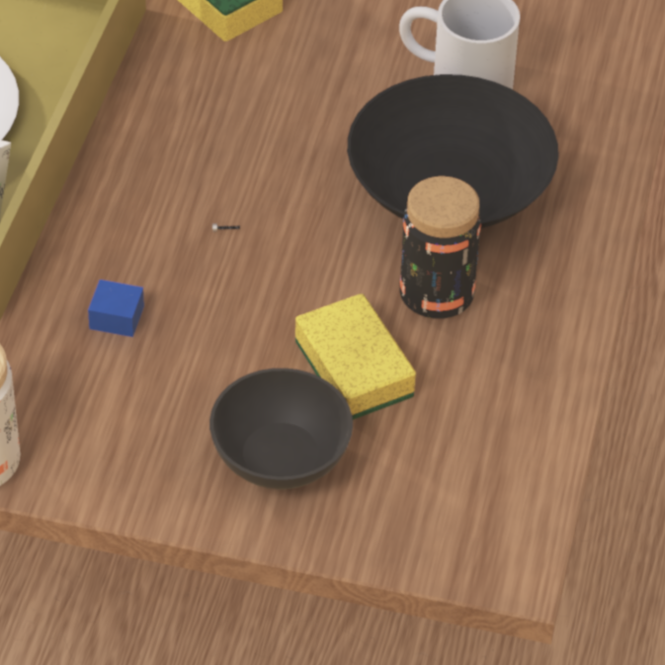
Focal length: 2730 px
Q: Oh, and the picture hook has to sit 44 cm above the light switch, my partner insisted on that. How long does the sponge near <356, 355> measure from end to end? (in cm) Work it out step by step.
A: Distance ≈ 222.1 cm
Edges: (322, 307), (387, 406)
Size in pixels = √((387 − 322)² + (406 − 307)²) = 118 px
Actual size = distance × size in pixels / focal length = 222.1 × 118 / 2730 = 9.6 cm
